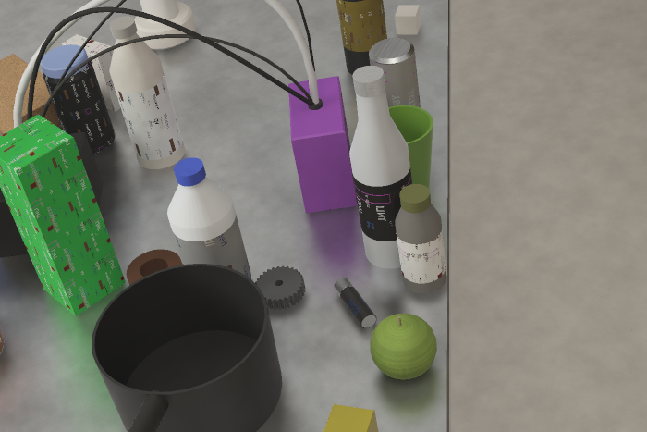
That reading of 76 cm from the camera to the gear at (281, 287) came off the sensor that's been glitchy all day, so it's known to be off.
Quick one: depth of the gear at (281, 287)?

117.6 cm

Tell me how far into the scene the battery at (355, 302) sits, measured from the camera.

113.7 cm

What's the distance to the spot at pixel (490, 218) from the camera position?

224.7 cm

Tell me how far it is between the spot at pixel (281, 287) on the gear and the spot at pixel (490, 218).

113.9 cm

